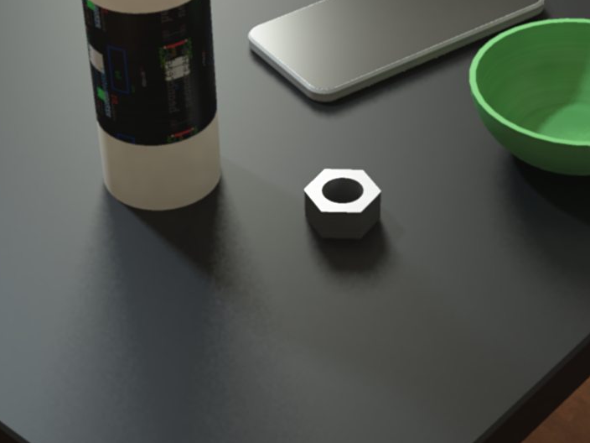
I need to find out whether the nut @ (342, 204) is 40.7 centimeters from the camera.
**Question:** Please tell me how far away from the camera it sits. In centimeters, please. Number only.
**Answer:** 78.7

